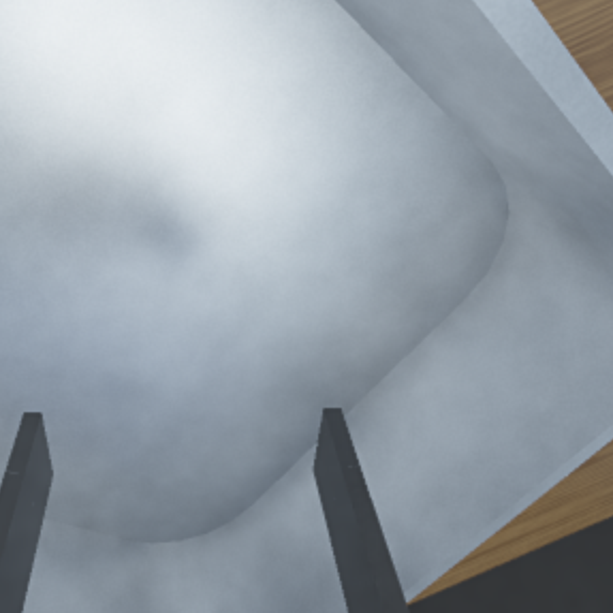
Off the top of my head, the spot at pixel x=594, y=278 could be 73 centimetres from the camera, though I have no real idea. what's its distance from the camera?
approximately 19.6 centimetres
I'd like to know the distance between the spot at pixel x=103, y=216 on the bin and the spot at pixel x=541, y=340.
approximately 15.4 centimetres
